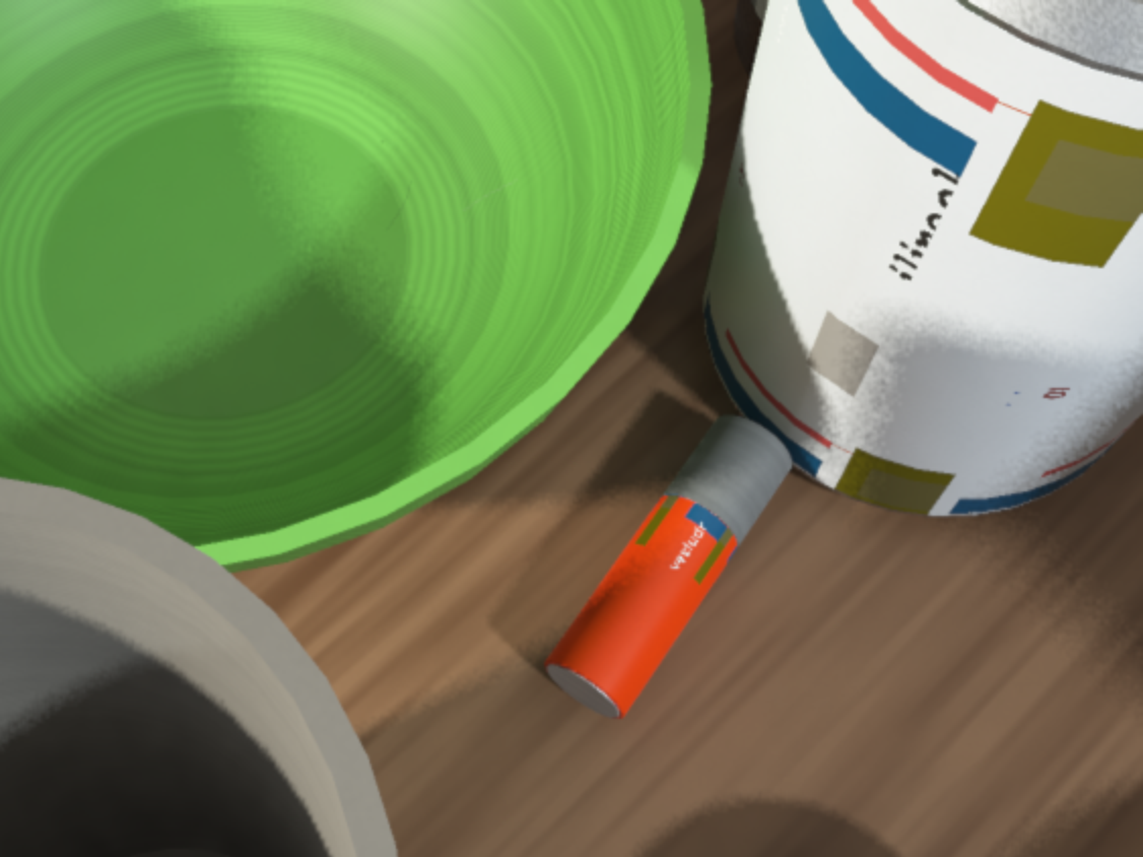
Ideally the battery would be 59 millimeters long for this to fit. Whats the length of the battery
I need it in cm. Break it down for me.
Distance from the camera ≈ 21.0 cm
Edges: (576, 700), (762, 426)
Apparent span = √((762 − 576)² + (700 − 426)²) = 331 px
Focal length ≈ 1370 px
Physical span = distance from the camera × apparent span ÷ focal length = 21.0 × 331 ÷ 1370 = 5.1 cm
